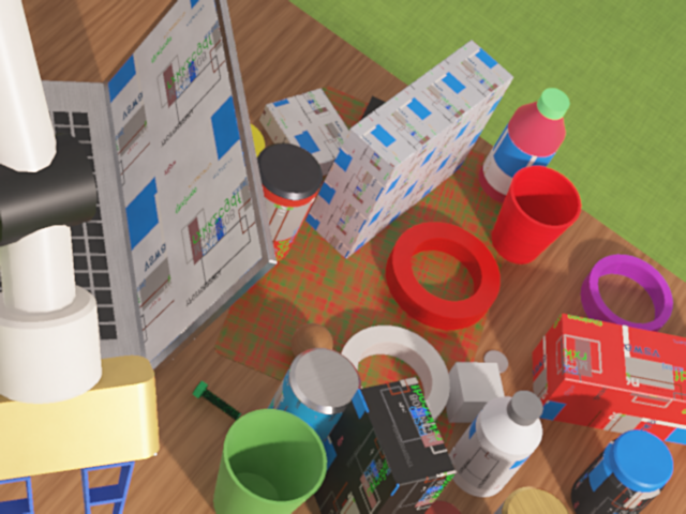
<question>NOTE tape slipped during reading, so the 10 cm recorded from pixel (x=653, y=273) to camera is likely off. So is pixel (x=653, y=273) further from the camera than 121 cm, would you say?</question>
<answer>yes</answer>
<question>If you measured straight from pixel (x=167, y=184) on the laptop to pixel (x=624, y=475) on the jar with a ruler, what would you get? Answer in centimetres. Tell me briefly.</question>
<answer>Between pixel (x=167, y=184) on the laptop and pixel (x=624, y=475) on the jar, the distance is 50 cm.</answer>
